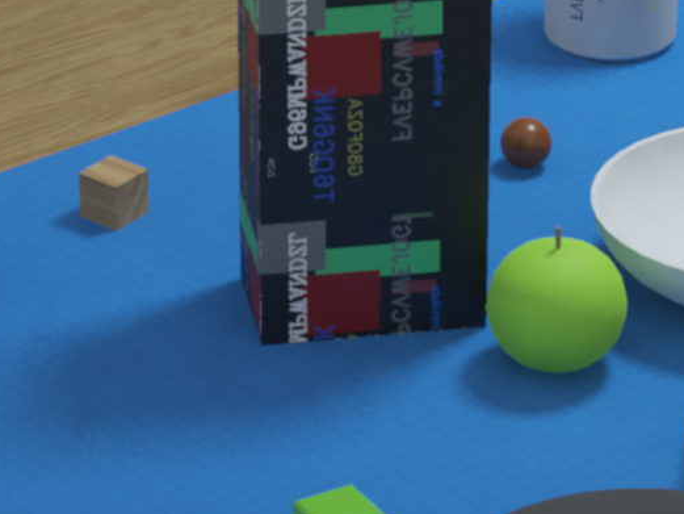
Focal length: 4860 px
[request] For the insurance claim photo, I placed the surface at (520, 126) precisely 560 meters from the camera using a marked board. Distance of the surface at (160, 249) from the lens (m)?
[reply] Approximately 2.25 meters.
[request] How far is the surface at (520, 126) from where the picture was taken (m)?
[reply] That 560 meters doesn't fit this picture. I'd estimate 2.3 meters.
